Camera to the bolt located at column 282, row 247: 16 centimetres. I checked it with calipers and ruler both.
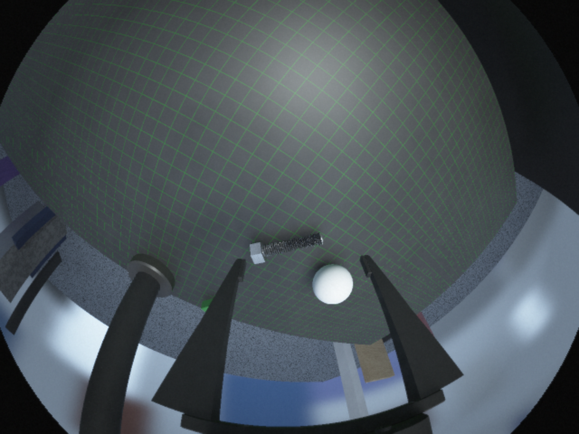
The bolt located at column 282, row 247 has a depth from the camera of 16 centimetres.
